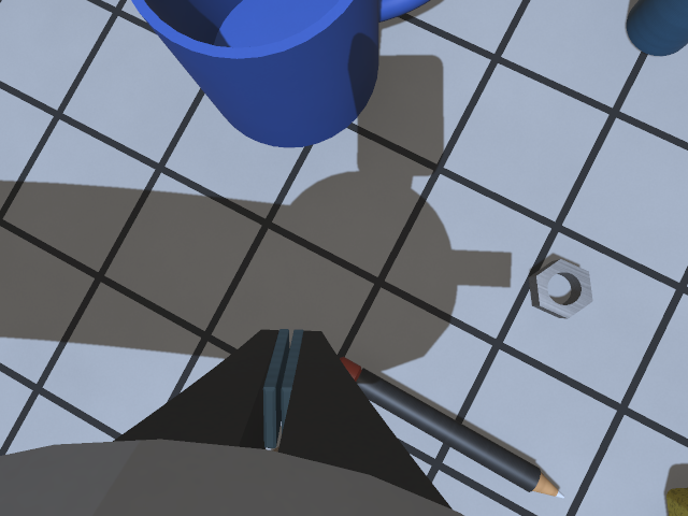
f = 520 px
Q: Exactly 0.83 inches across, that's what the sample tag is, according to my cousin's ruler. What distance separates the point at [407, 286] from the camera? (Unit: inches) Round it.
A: Roughly 8 inches.
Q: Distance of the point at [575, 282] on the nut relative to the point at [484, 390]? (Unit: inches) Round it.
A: Roughly 2 inches.
